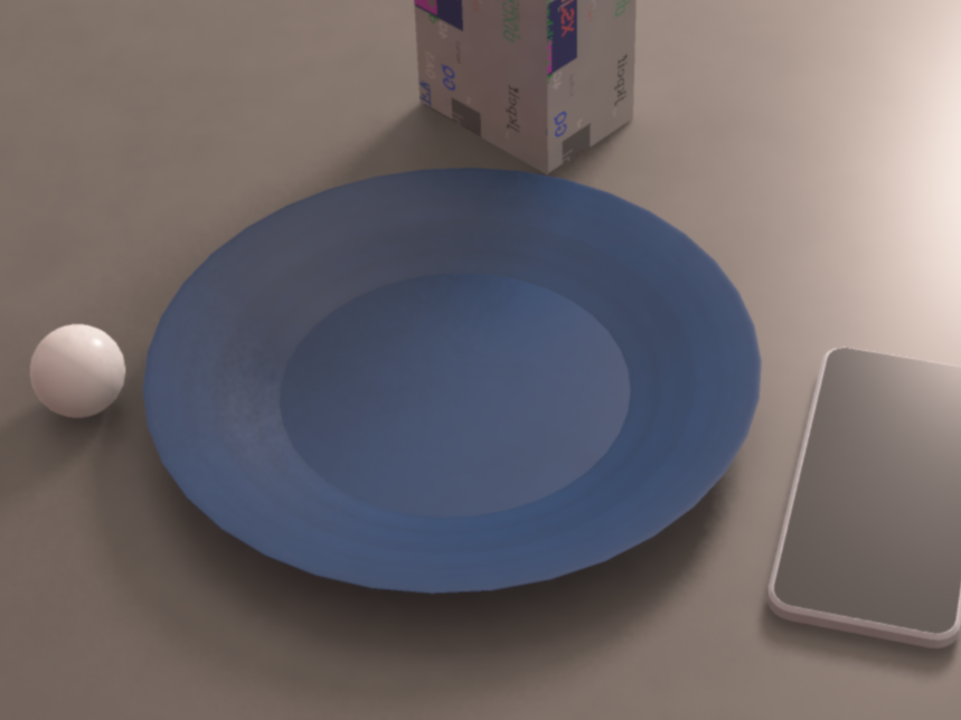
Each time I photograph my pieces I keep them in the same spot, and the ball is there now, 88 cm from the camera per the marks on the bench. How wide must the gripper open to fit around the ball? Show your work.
Distance ~ 88.0 cm (your figure)
Endpoints: (44, 404), (110, 338)
Apparent span = sqrt((110 - 44)**2 + (404 - 338)**2) = 93 px
Focal length ~ 2070 px
Physical span = distance * apparent span / focal length = 88.0 * 93 / 2070 = 4.0 cm
